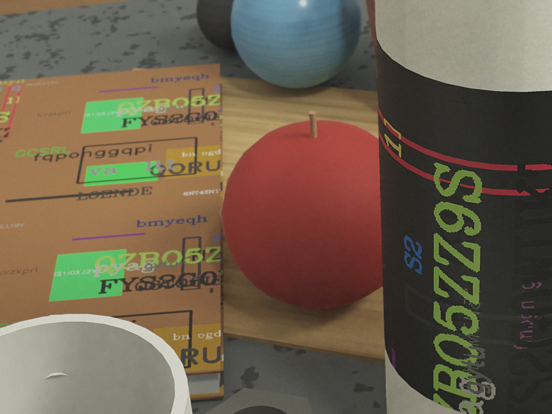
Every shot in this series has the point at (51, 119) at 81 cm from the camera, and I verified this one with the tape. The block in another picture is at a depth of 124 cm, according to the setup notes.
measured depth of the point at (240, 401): 56 cm.
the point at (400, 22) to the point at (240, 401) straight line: 21 cm.
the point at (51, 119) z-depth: 81 cm.
